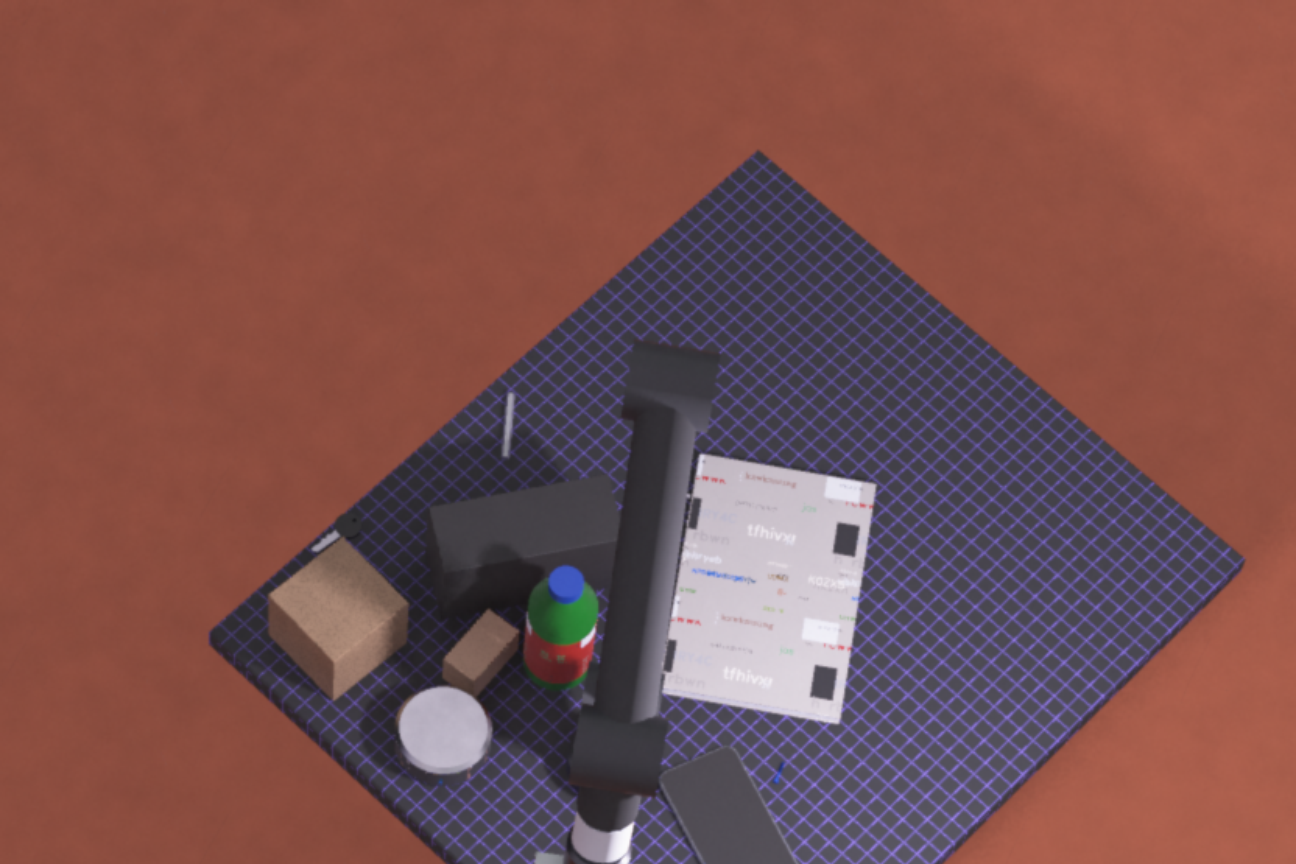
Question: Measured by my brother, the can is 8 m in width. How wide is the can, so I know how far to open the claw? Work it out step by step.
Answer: 8 m can't be right, so I'll go by the picture.
Distance ≈ 392.9 cm
Opposite edges: (394, 735), (491, 735)
Apparent size = 491 − 394 = 97 px
Focal length ≈ 4510 px
True size = distance × apparent size ÷ focal length = 392.9 × 97 ÷ 4510 = 8.5 cm
